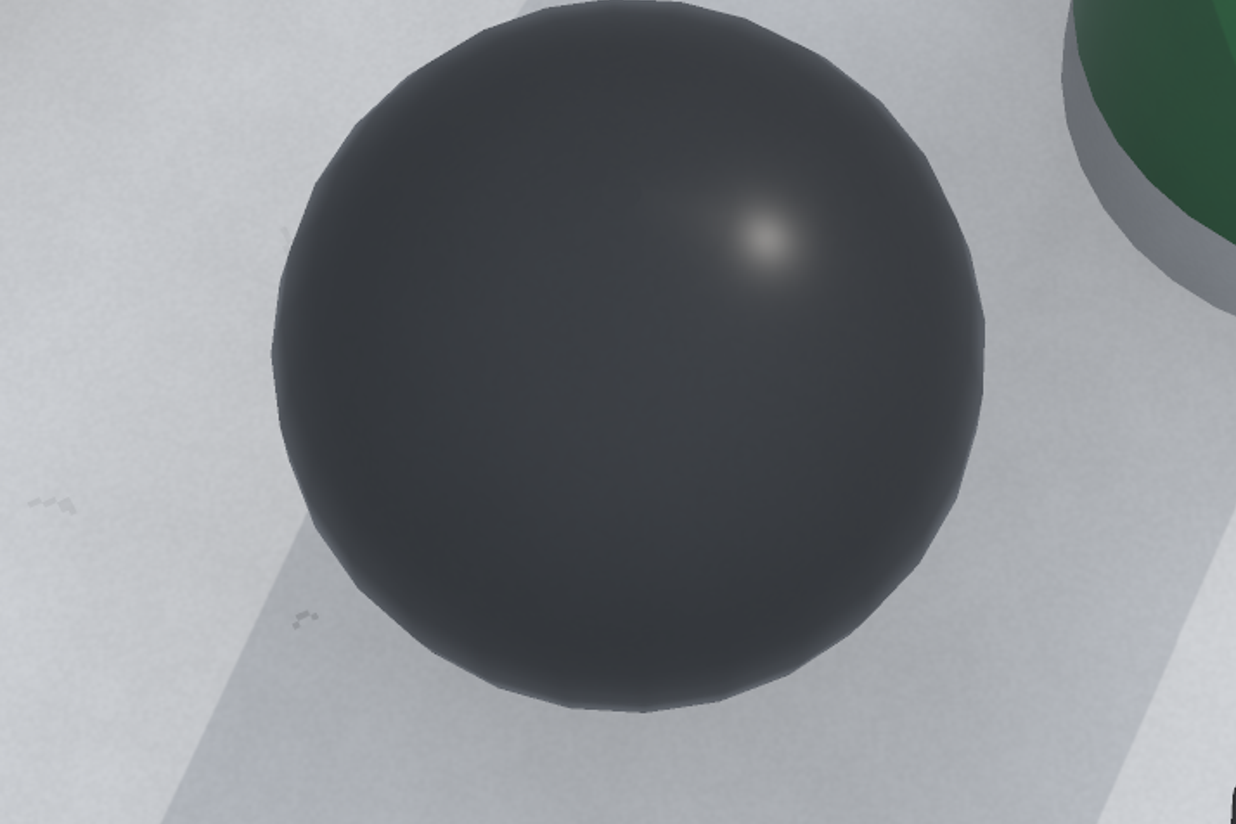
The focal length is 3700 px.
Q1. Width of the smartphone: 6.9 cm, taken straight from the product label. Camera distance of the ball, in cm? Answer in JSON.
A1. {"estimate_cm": 31.4}

